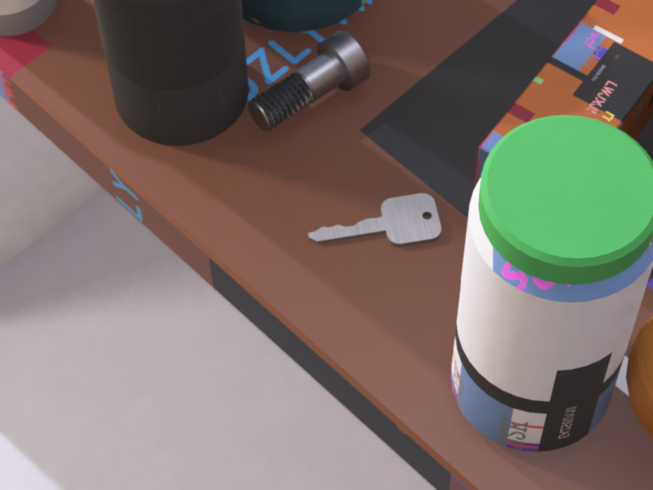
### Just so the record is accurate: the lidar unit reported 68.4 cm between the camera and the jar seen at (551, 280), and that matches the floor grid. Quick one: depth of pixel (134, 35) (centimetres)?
85.3 cm

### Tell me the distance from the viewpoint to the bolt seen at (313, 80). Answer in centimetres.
92.7 cm

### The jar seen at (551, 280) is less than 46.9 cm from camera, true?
no

